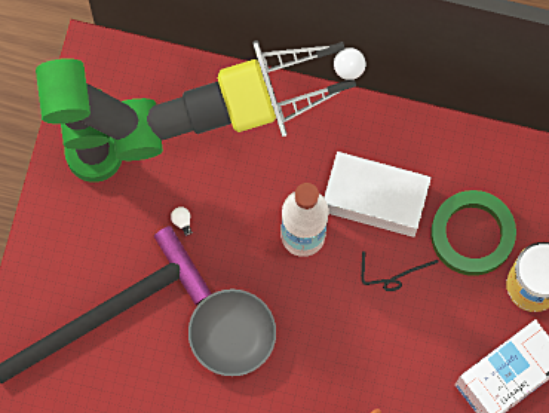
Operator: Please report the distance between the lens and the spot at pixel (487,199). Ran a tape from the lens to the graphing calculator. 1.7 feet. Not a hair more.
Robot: ~9.1 feet.
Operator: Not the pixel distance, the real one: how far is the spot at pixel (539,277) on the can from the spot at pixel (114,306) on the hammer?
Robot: ~1.8 feet.
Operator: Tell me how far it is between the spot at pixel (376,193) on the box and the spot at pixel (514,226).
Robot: ~0.6 feet.
